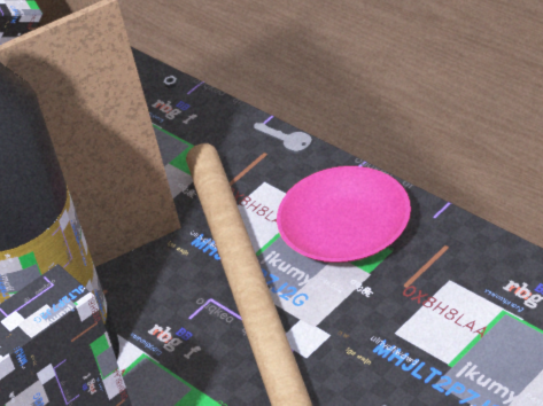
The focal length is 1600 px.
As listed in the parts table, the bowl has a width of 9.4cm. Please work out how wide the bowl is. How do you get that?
Real size ~ 9.4 cm, as given
There's nothing to calculate: the width is 9.4 cm.
